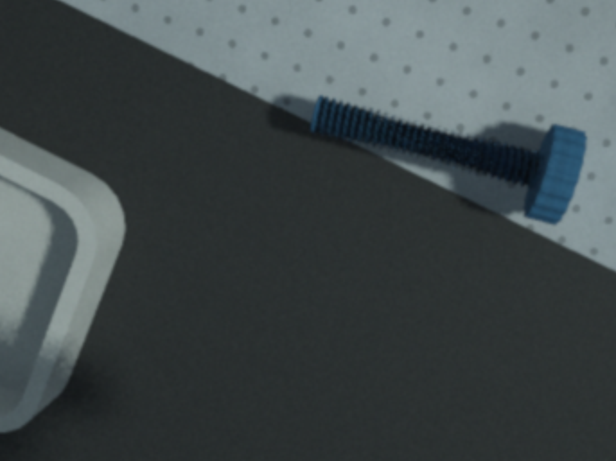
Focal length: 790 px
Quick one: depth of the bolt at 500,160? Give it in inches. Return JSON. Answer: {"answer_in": 9.2}
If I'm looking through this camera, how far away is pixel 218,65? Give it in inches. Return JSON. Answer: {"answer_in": 10.3}
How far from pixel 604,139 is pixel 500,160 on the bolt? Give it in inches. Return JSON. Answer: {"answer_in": 1.5}
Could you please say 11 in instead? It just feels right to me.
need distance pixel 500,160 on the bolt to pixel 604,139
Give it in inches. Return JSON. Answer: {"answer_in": 1.5}
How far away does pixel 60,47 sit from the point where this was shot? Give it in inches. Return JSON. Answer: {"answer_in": 10.6}
